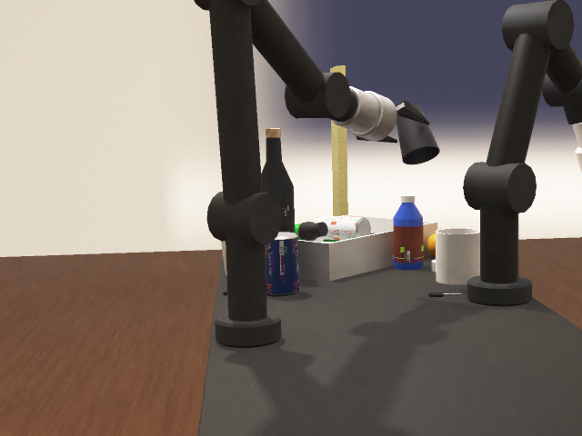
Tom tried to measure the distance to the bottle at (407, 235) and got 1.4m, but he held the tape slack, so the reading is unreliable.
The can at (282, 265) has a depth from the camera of 1.65m.
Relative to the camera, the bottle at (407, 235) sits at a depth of 1.88m.
